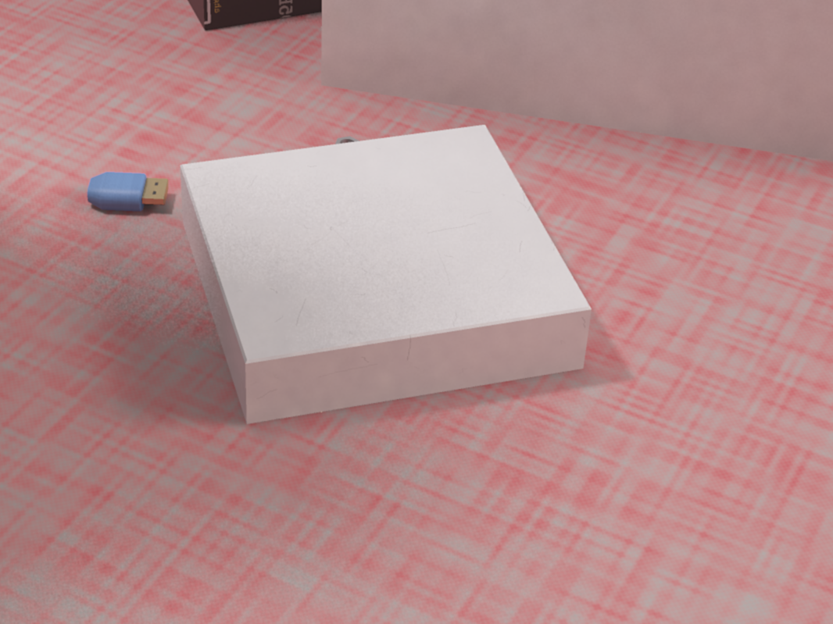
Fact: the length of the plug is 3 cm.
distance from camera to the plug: 67 cm
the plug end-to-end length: 3 cm
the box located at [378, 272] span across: 12 cm
